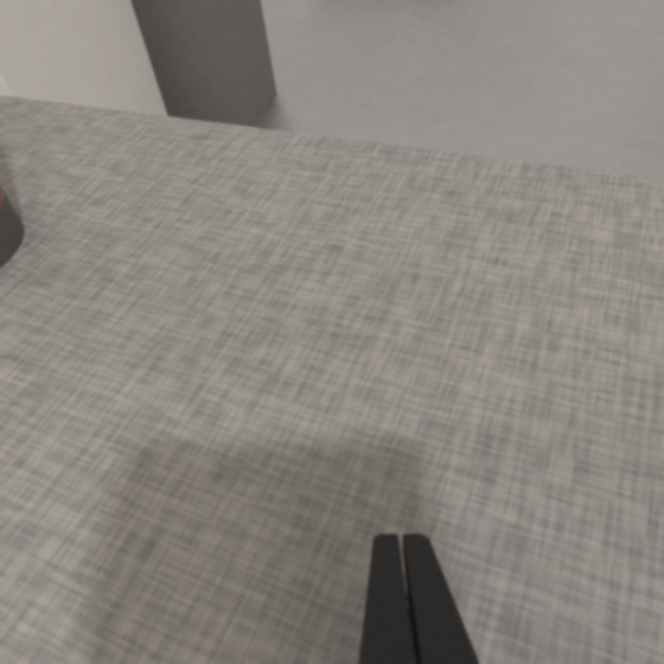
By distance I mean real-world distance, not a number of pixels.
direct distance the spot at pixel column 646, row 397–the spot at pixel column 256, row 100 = 168.3 centimeters
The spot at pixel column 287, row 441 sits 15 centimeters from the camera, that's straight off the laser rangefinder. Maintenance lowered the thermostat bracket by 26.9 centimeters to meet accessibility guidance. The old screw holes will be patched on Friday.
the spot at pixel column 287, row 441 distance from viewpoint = 15 centimeters
